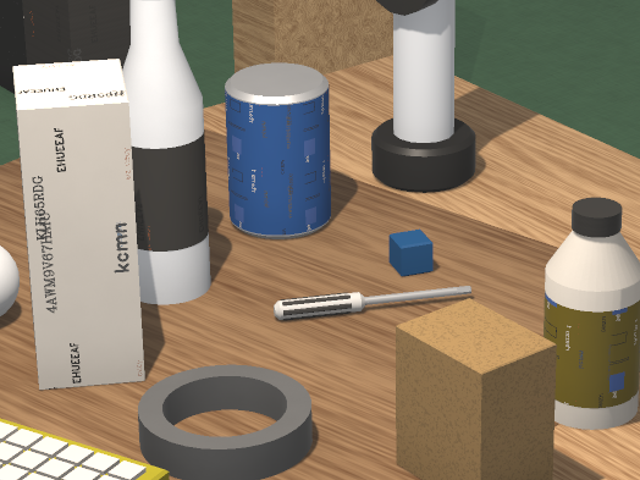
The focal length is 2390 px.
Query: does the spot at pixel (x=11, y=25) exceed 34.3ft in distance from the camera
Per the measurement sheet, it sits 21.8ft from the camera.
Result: no
